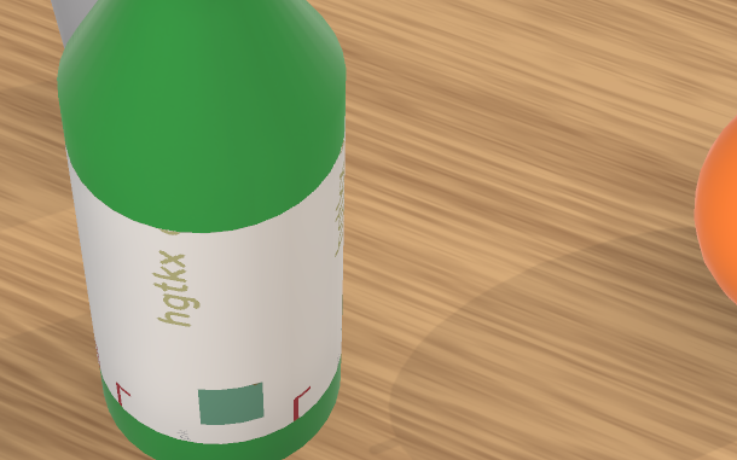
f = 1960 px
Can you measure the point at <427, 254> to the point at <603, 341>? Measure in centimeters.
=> I get 5.6 centimetres.
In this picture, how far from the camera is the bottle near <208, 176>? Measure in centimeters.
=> The depth is 41.4 centimetres.
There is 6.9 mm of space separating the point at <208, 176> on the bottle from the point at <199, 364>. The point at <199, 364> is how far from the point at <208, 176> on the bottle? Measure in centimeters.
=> Roughly 6.9 centimetres. The 6.9 mm figure must have the wrong number or unit.
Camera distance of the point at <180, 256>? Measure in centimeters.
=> 43.4 centimetres from the camera.
